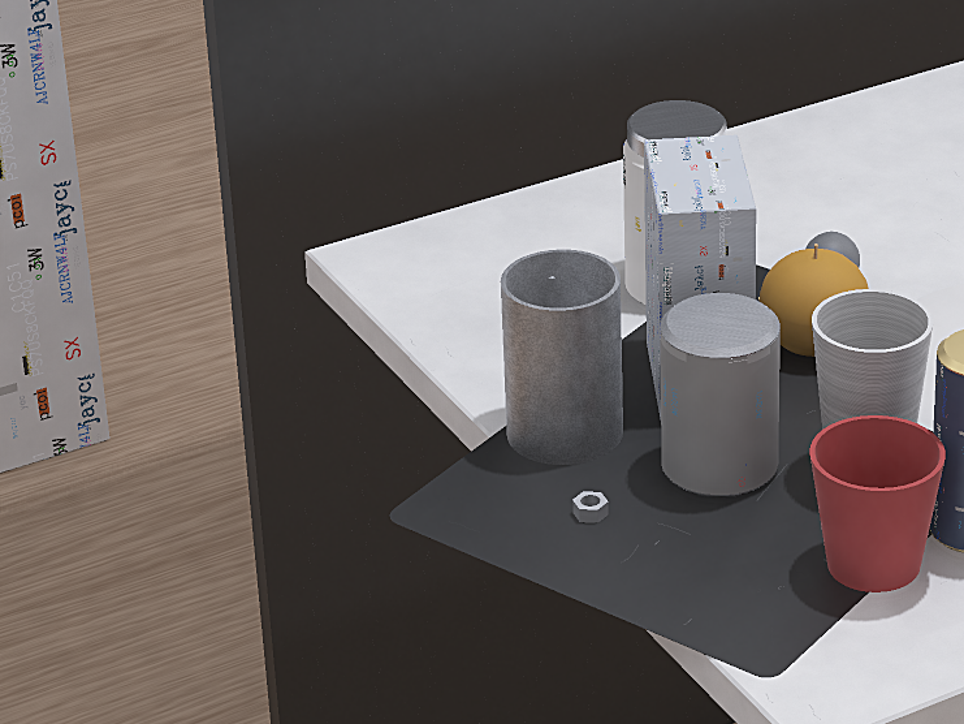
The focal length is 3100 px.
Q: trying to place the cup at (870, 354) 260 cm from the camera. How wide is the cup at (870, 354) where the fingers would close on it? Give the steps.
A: Depth ≈ 189.7 cm
Edges: (816, 361), (927, 353)
Apparent span = √((927 − 816)² + (361 − 353)²) = 111 px
Actual span = depth × apparent span ÷ focal length = 189.7 × 111 ÷ 3100 = 6.8 cm
